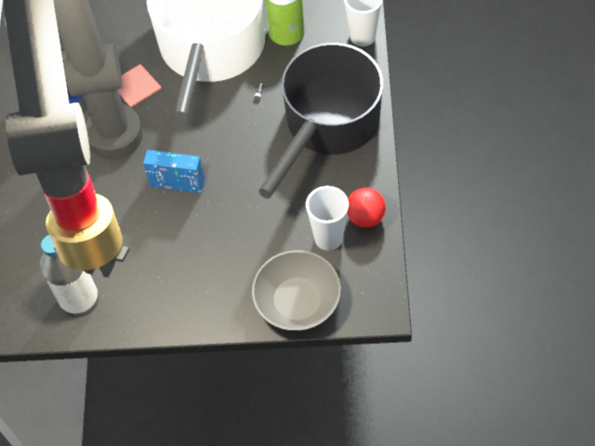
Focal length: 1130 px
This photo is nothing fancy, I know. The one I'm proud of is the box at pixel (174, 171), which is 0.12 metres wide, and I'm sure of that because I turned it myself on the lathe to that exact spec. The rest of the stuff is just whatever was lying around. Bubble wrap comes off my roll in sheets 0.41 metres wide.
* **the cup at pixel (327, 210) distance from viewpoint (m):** 2.25
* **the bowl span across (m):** 0.17
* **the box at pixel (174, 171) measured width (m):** 0.12
